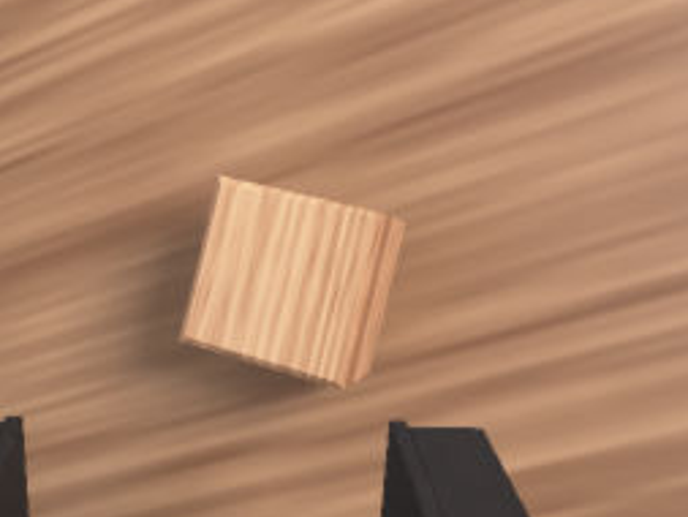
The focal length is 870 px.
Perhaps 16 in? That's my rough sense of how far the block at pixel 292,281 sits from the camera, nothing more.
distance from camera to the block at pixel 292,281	6.1 in
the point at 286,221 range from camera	6.1 in
